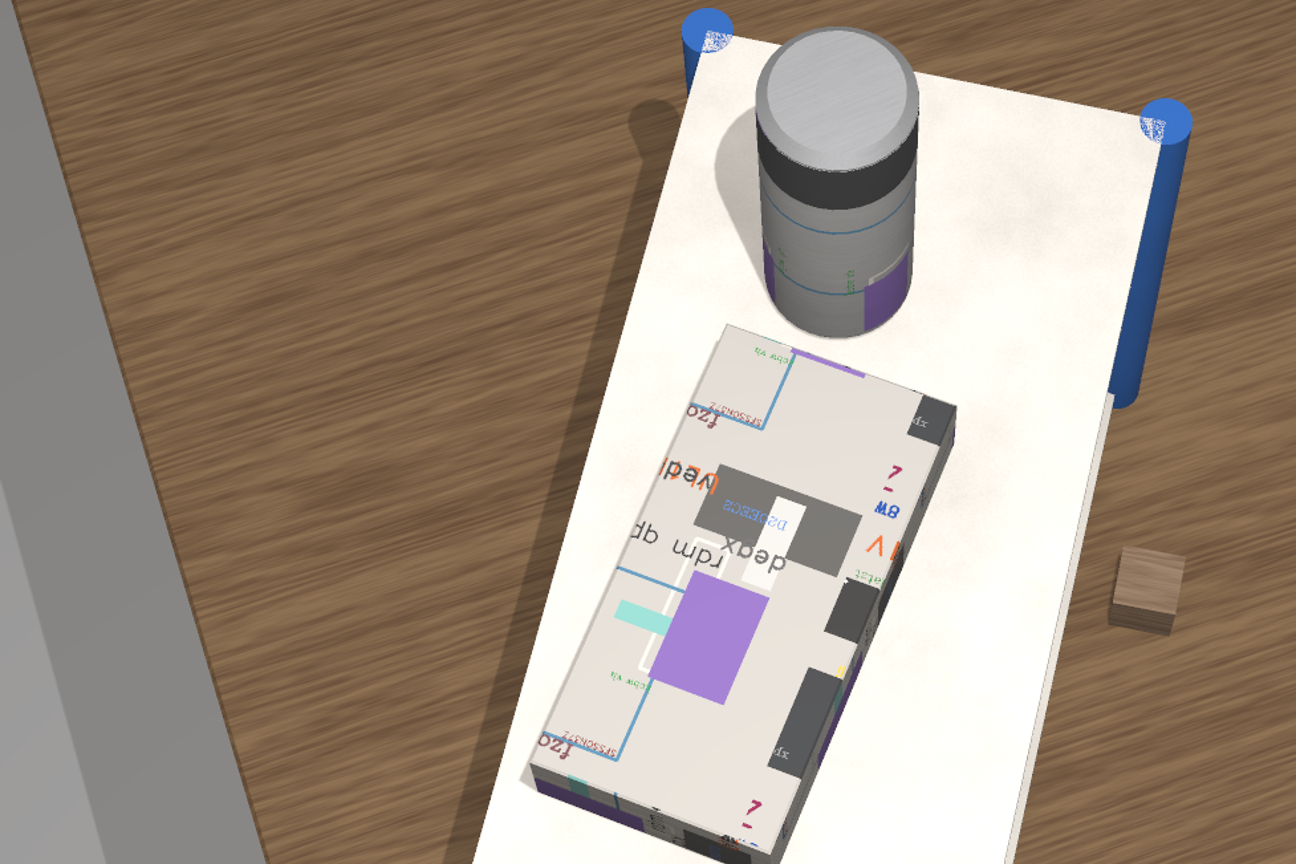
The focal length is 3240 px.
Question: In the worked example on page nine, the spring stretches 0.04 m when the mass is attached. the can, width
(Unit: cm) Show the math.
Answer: Distance from the camera ≈ 107.3 cm
Endpoints: (759, 182), (915, 182)
Size in pixels = 915 - 759 = 156 px
Physical size = distance from the camera · size in pixels / focal length = 107.3 · 156 / 3240 = 5.2 cm
